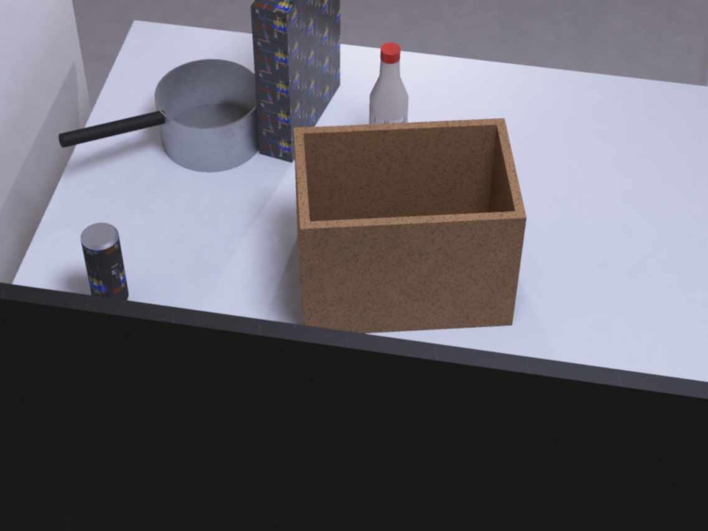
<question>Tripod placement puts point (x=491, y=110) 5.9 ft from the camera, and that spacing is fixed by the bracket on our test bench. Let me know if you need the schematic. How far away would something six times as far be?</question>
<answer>35.4 ft.</answer>
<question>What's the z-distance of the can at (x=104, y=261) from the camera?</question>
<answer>Approximately 4.9 ft.</answer>
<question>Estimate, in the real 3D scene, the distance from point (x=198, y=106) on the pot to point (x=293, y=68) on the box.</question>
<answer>Approximately 0.7 ft.</answer>
